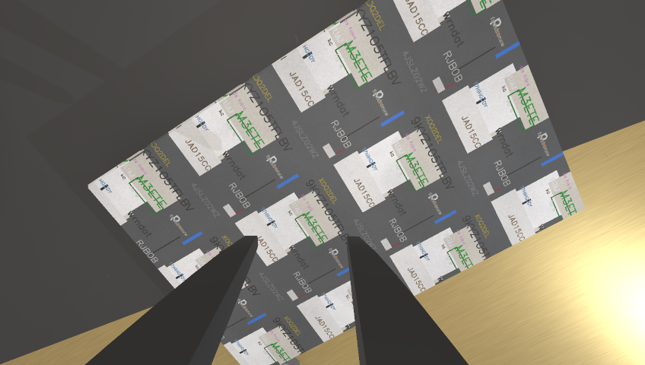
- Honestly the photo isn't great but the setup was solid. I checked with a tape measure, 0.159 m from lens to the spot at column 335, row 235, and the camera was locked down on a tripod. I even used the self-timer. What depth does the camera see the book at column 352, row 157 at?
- The camera is 0.148 m from the book at column 352, row 157.
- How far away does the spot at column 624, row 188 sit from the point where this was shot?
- 0.175 m from the camera.
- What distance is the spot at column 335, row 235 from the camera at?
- 0.159 m from the camera.
